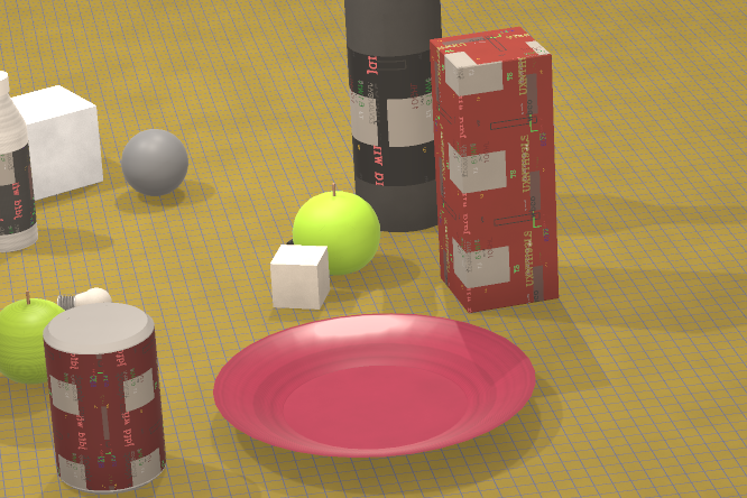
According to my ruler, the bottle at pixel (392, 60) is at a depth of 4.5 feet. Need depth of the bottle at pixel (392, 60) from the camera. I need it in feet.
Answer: Depth: 4.5 feet.
